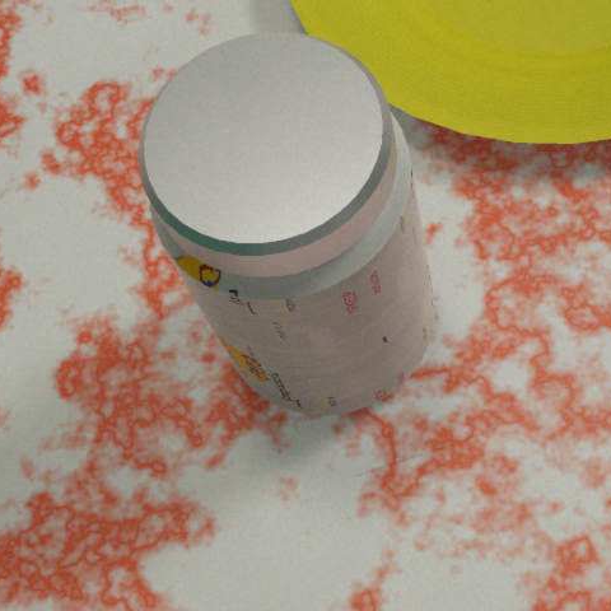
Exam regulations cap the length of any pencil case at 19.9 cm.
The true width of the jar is 5.9 cm.
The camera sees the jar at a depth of 27.5 cm.
